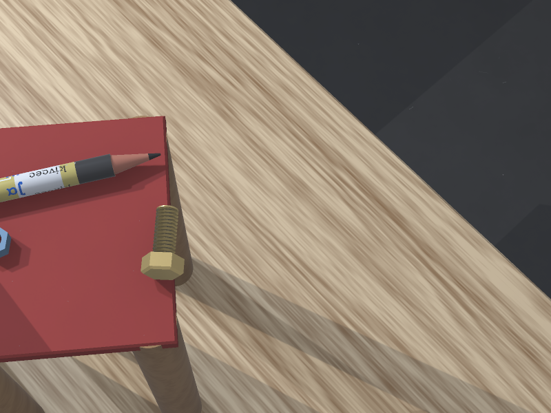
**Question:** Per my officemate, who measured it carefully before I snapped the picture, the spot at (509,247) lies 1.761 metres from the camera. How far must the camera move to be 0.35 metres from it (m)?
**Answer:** 1.411 metres

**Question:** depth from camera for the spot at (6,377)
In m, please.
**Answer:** 0.653 metres

